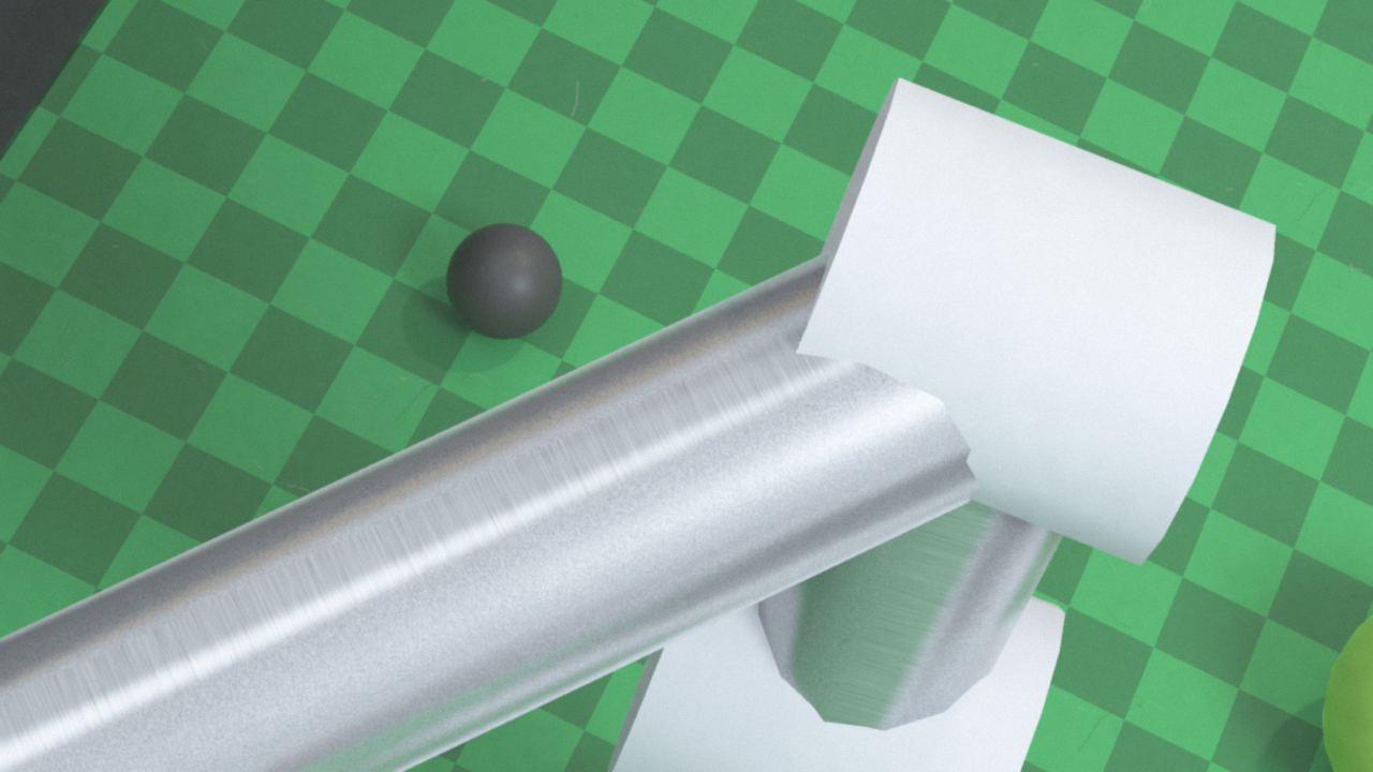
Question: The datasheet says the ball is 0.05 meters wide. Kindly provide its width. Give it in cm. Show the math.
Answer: Actual size ≈ 5.0 cm (your figure)
There's nothing to calculate: the width is 5.0 cm.
